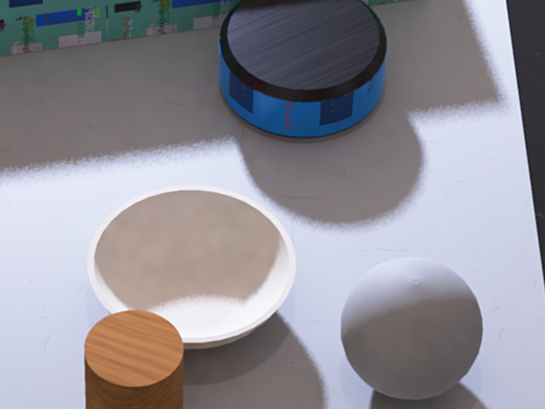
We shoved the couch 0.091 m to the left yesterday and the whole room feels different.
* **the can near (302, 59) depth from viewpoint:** 1.6 m
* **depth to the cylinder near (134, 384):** 1.5 m
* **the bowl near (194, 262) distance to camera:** 1.6 m
